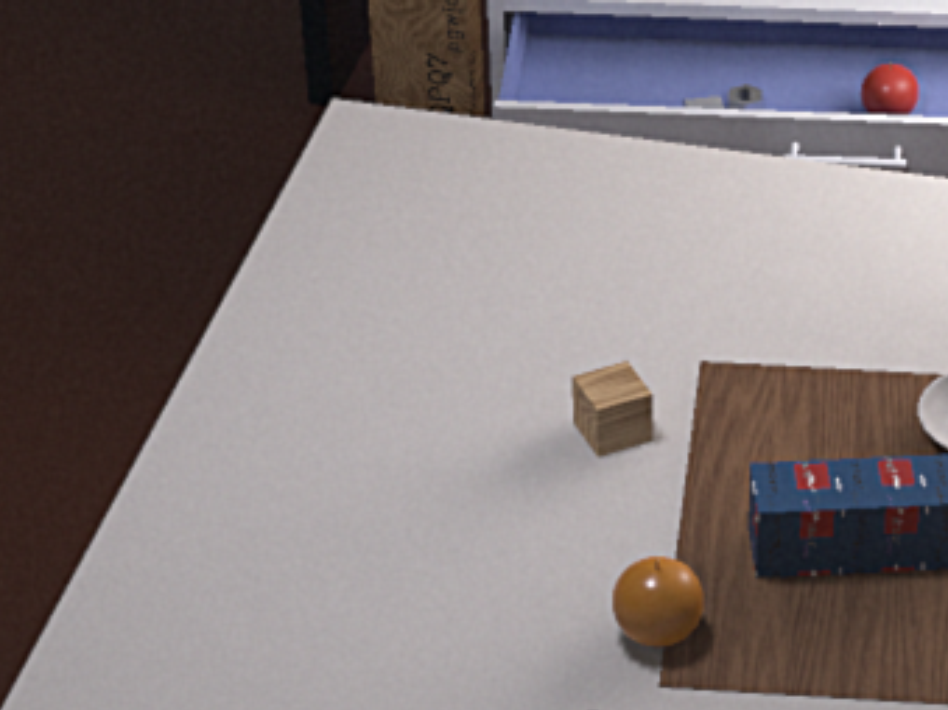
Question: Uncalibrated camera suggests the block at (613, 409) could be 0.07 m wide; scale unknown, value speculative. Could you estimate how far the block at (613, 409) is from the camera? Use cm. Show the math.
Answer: Actual size: about 7.6 cm
Edges: (573, 420), (651, 397)
Size in the image = sqrt((651 - 573)^2 + (420 - 397)^2) = 81 px
Focal length: about 3220 px
Depth = focal length * actual size / size in the image = 3220 * 7.6 / 81 = 302.1 cm
